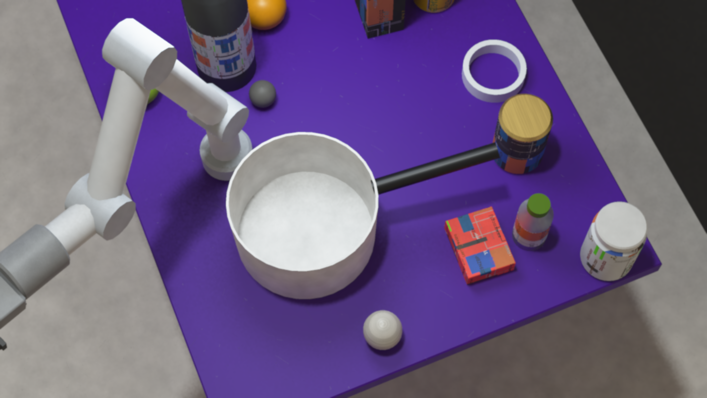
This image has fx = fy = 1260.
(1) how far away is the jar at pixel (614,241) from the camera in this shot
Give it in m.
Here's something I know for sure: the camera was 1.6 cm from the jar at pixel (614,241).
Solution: About 1.6 metres, going by the photo. Is 1.6 cm a typo?
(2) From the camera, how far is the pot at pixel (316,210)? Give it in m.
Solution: About 1.8 metres.
